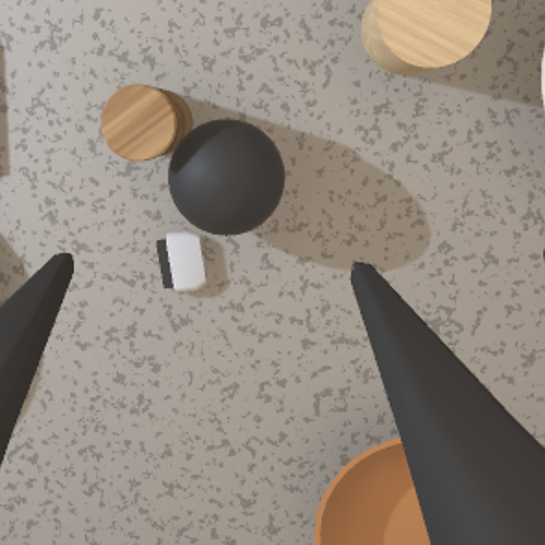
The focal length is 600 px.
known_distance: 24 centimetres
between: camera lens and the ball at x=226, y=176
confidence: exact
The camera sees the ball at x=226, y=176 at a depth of 24 centimetres.
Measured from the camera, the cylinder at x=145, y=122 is 23.3 centimetres away.
